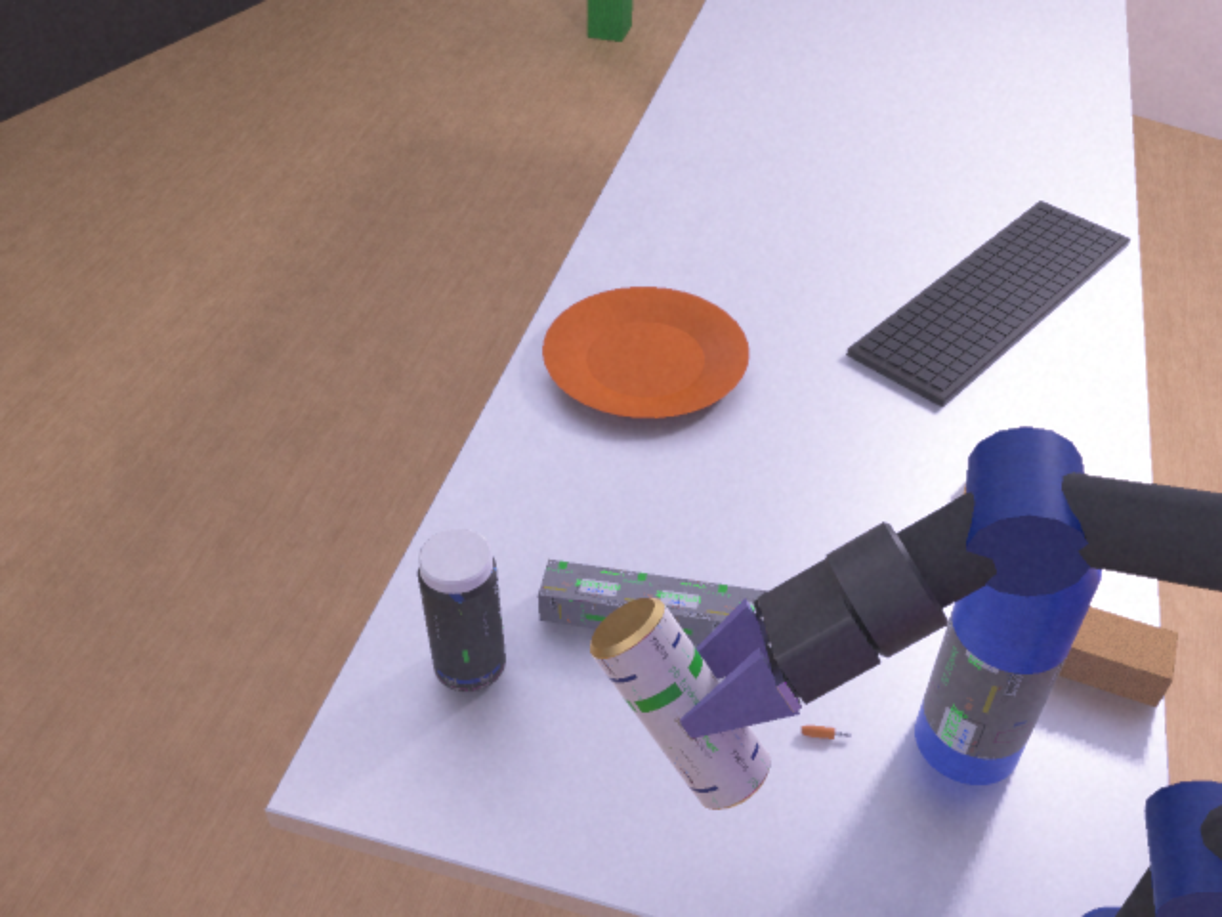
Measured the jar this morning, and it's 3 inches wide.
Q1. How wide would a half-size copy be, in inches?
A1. 1.5 inches.

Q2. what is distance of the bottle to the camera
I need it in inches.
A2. ~42.1 inches.

